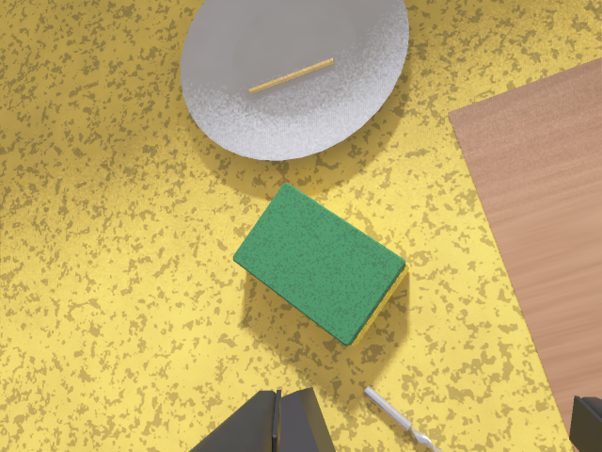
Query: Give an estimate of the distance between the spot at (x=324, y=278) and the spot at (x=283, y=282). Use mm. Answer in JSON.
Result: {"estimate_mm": 25}
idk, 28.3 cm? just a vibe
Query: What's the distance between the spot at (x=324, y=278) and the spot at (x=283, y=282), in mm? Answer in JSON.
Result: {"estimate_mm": 25}
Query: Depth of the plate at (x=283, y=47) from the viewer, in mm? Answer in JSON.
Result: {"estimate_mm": 371}
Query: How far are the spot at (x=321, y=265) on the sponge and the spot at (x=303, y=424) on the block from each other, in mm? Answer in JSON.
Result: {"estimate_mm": 88}
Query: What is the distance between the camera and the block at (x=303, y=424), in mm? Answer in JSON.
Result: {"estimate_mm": 282}
